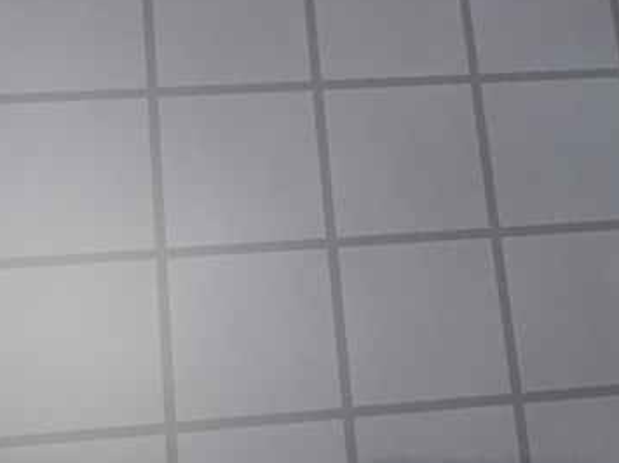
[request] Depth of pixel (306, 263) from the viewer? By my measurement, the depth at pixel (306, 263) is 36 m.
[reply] I think there's been a mix-up: it looks like 0.141 m, not 36 m.
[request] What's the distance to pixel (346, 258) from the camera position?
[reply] about 0.142 m
